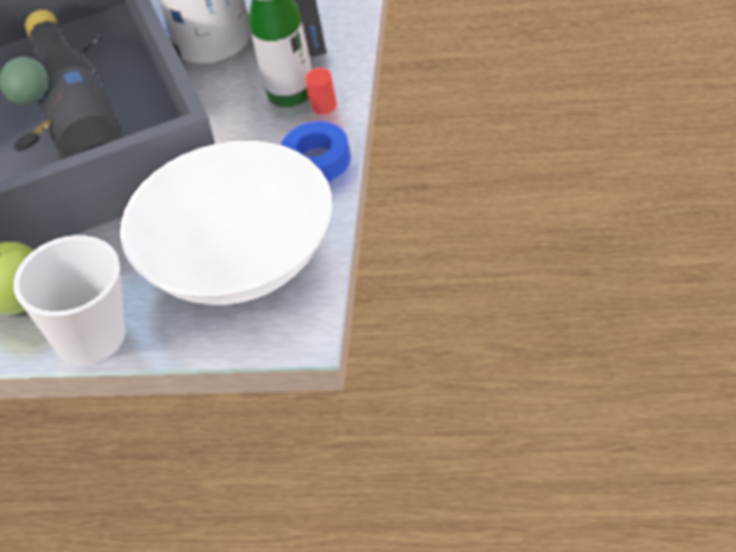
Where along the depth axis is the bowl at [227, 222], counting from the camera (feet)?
5.1 feet

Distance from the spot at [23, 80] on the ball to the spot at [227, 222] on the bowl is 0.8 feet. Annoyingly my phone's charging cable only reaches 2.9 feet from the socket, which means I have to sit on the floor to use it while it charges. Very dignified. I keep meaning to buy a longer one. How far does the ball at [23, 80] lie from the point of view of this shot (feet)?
5.6 feet

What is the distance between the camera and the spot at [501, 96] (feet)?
8.9 feet

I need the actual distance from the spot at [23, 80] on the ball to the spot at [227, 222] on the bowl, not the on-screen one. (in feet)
0.8 feet

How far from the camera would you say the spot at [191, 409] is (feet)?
7.8 feet

